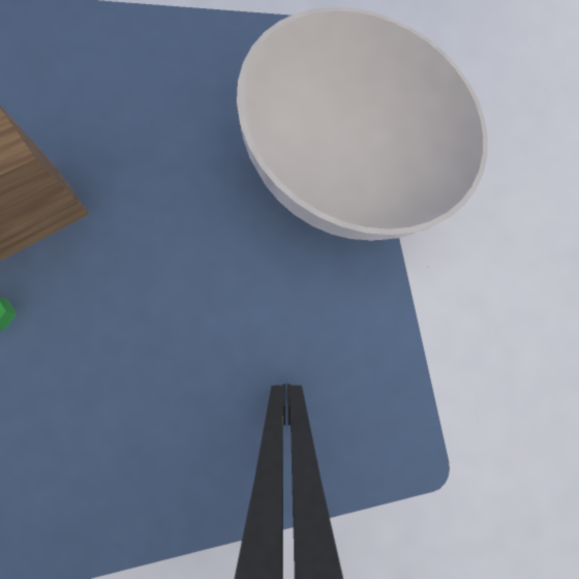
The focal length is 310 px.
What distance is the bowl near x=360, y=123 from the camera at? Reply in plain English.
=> 22.5cm or so.
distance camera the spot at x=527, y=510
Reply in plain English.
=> I'd estimate 18.9cm.
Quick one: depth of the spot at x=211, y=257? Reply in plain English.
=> Looks like 19cm.
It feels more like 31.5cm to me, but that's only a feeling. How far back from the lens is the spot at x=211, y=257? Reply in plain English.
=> The spot at x=211, y=257 sits about 19cm away.
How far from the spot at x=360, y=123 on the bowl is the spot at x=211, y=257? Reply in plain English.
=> The distance is about 14.4cm.
